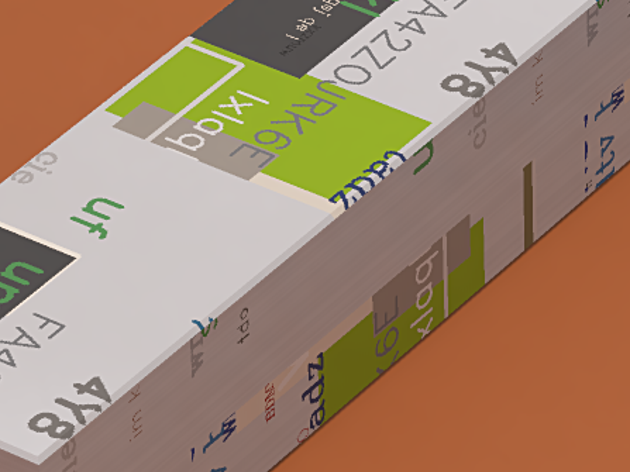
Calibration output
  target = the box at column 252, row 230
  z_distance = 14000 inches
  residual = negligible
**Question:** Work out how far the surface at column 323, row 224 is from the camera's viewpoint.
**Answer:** 44.7 inches

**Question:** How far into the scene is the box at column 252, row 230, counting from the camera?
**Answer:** It looks closer to 44.7 inches, so I'd double-check that 14000 inches.

